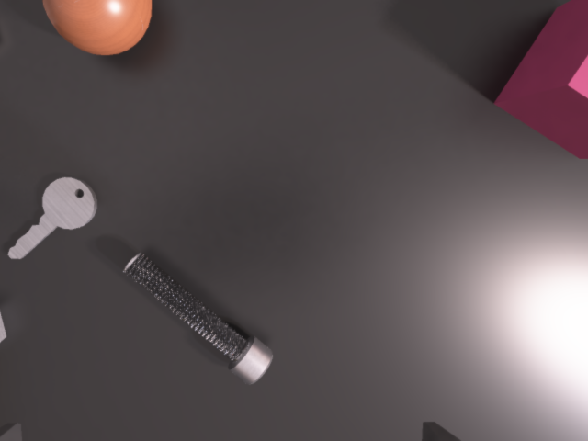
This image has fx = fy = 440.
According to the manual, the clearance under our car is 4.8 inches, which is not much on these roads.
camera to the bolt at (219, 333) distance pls ~7.5 inches
